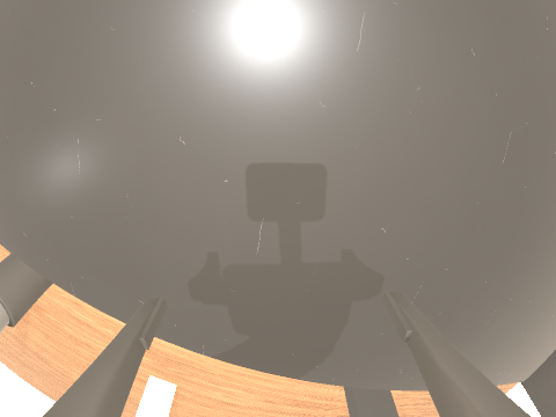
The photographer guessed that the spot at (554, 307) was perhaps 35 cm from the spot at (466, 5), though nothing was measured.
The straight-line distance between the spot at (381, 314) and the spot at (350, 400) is 109.3 cm.
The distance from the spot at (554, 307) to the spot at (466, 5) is 48.7 cm.
